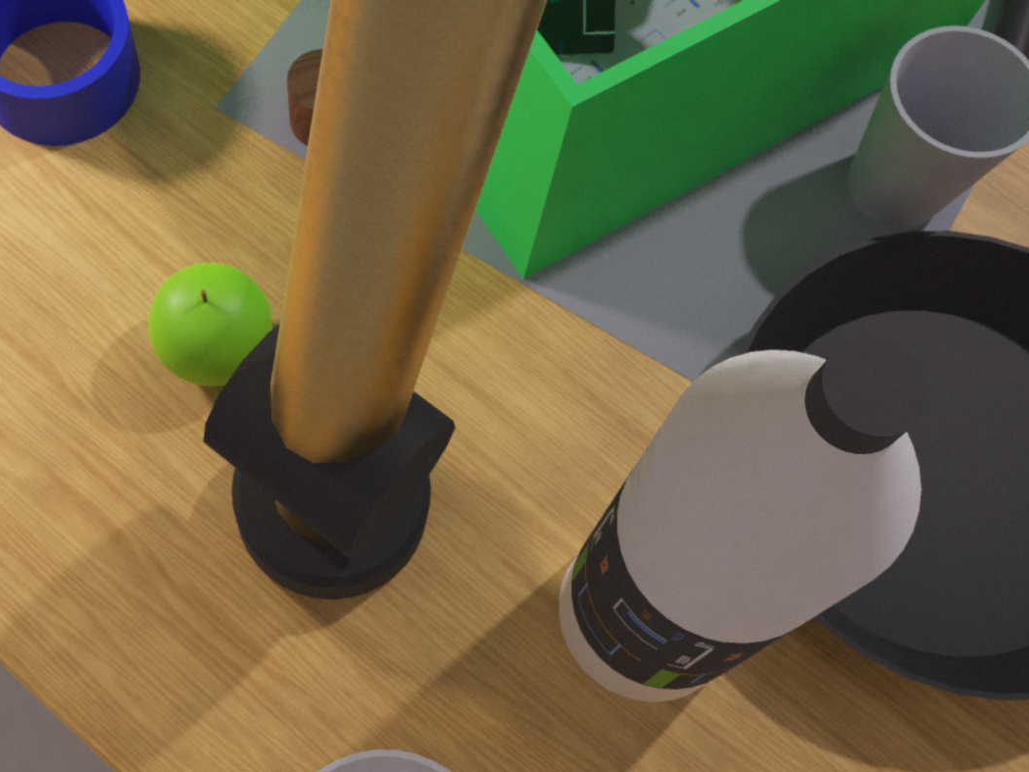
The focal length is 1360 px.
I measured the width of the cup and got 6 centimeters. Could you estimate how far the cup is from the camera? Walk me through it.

True size = 6.0 cm (given)
Opposite edges: (890, 68), (979, 179)
Apparent size = √((979 - 890)² + (179 - 68)²) = 142 px
Depth = focal length × true size / apparent size = 1360 × 6.0 / 142 = 57.5 cm
